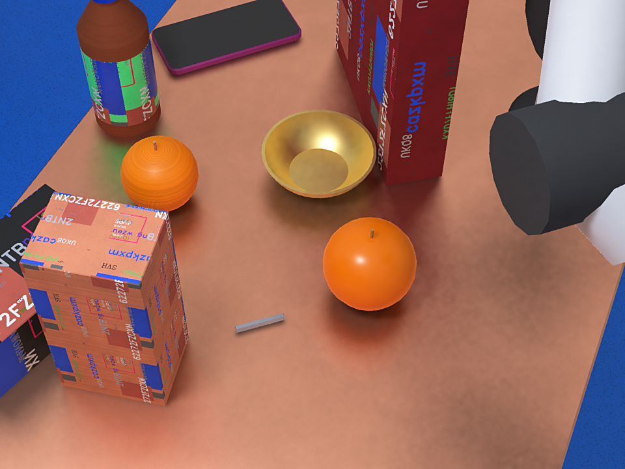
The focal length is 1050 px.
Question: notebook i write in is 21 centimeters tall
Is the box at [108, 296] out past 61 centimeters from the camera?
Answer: Yep.

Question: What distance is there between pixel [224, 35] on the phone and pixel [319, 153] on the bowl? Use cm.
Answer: 19.4 centimeters.

